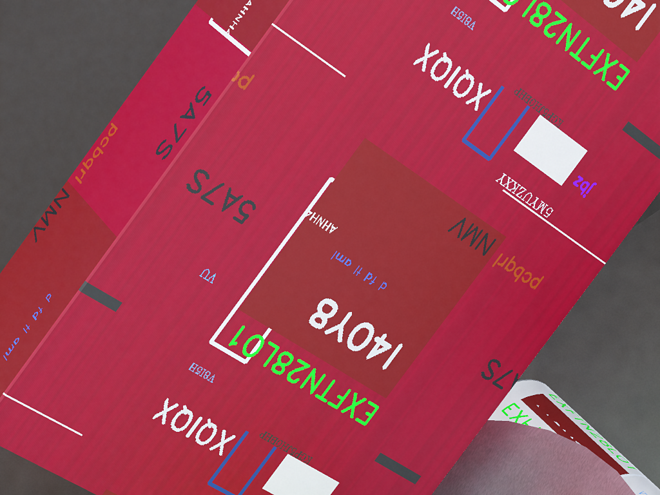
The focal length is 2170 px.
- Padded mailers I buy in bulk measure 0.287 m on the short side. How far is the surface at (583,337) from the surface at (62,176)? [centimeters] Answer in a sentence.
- The distance is about 49.2 cm.
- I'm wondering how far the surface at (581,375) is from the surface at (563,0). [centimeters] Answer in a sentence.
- It comes to 36.1 cm.
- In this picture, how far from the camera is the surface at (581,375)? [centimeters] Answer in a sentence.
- The surface at (581,375) sits about 115.1 cm away.
